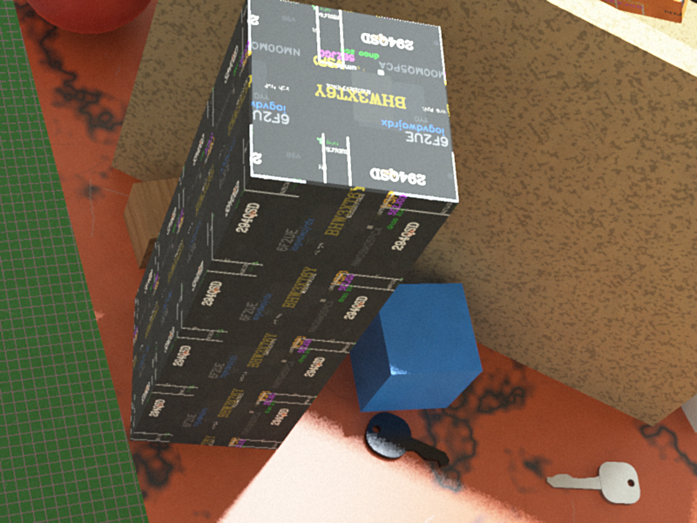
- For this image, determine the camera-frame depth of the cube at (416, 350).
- 58.1 centimeters
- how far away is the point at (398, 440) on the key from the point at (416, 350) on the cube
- 4.9 centimeters
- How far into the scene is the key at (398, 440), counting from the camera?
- 60.4 centimeters
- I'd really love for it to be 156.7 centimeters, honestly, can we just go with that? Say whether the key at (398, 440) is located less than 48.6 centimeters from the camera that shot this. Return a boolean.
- False
